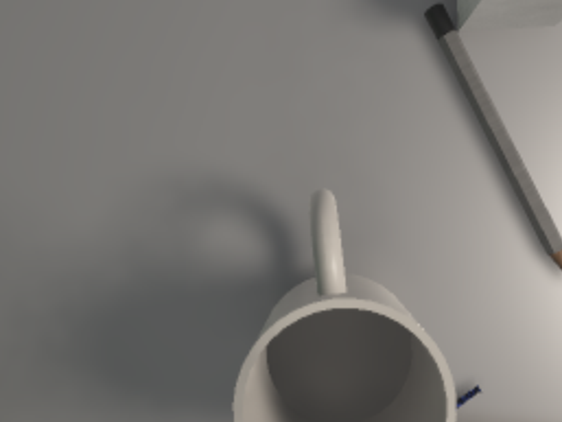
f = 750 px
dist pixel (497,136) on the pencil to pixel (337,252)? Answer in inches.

4.6 inches

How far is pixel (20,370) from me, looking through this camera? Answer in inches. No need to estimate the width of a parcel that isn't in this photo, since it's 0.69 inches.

13.5 inches

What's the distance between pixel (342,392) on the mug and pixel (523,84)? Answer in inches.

6.3 inches

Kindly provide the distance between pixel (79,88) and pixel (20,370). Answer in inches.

5 inches

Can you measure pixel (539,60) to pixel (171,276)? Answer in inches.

7.5 inches

